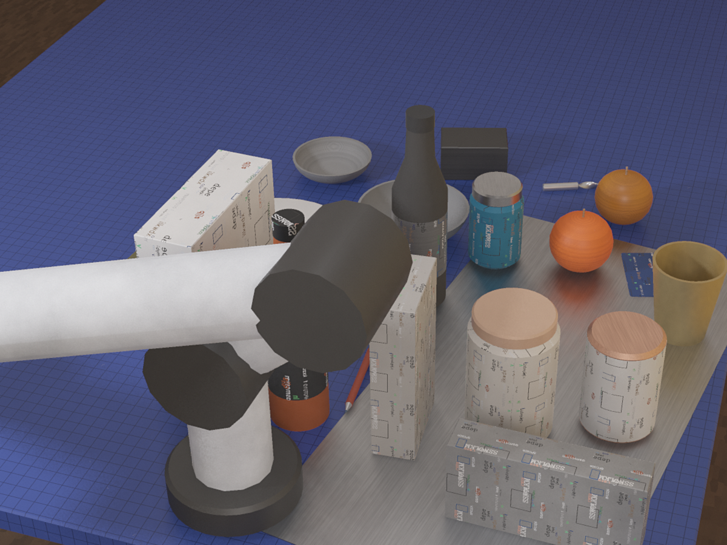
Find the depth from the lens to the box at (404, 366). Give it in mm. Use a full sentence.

The range from the camera to the box at (404, 366) is 1195 millimetres.

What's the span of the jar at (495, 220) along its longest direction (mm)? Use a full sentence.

The true length of the jar at (495, 220), not its pixel size, is 110 millimetres.

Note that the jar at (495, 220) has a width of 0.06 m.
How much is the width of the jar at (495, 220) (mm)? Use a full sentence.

The physical width of the jar at (495, 220) comes out to 60 millimetres.

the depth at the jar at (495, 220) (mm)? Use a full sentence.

Seen from the camera, the jar at (495, 220) lies at a depth of 1477 millimetres.

